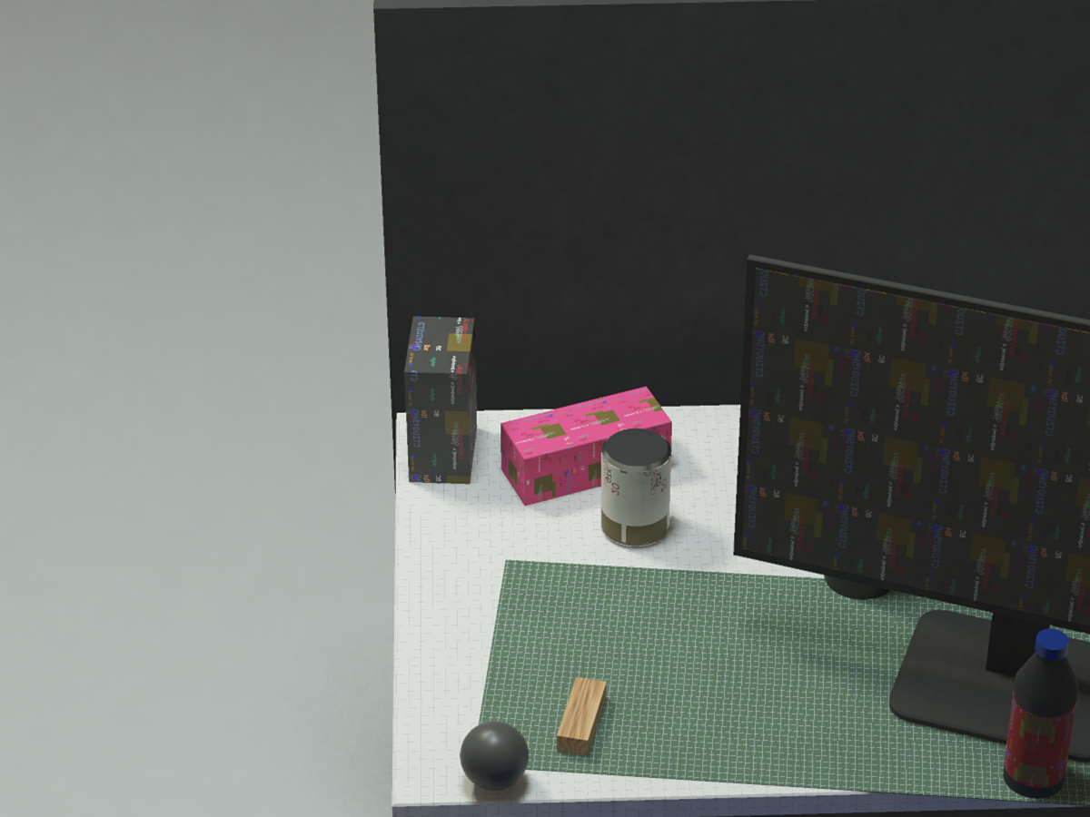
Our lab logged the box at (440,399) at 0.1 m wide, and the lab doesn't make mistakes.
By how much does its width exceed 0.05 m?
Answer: 0.05 m
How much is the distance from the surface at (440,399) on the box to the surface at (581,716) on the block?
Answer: 0.54 m
